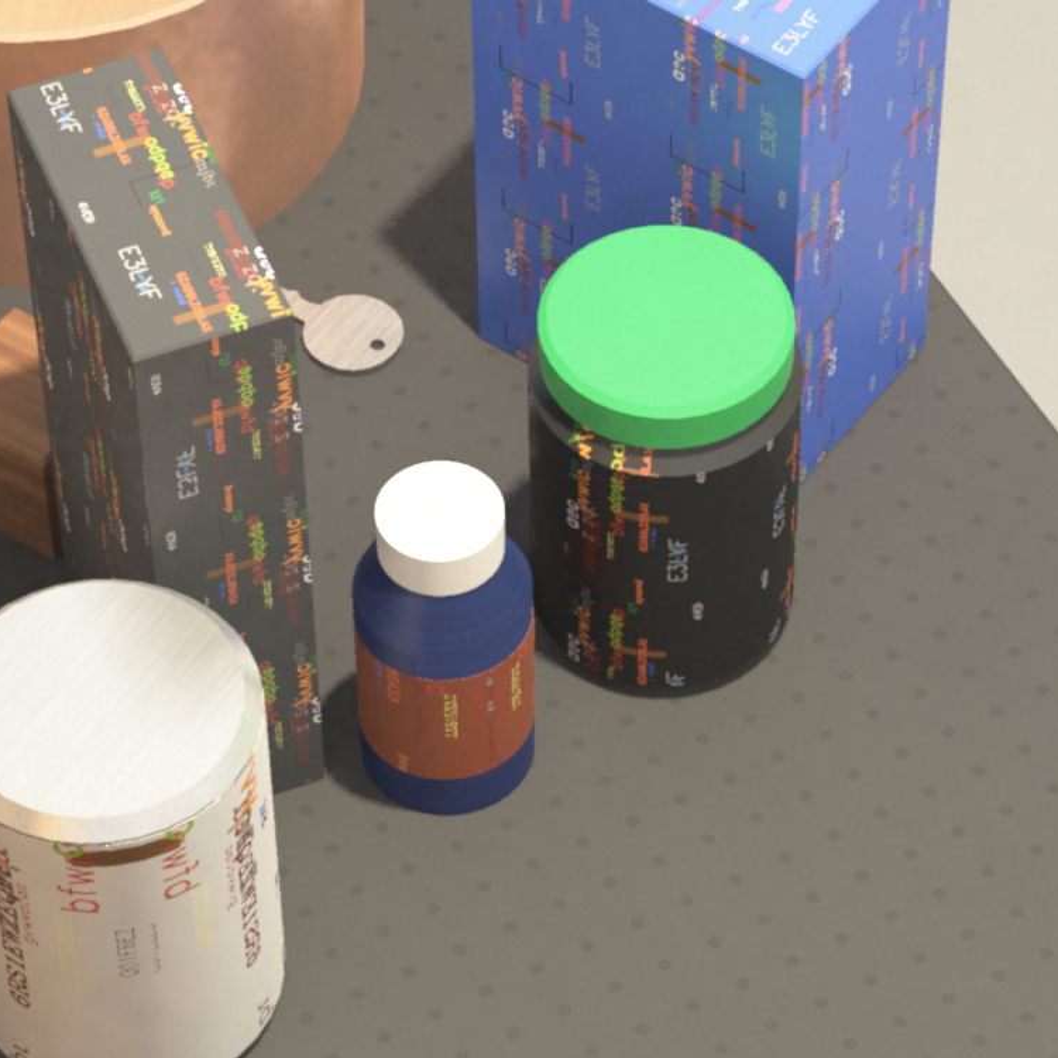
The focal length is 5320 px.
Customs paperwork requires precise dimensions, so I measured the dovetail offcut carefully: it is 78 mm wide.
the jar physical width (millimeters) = 65
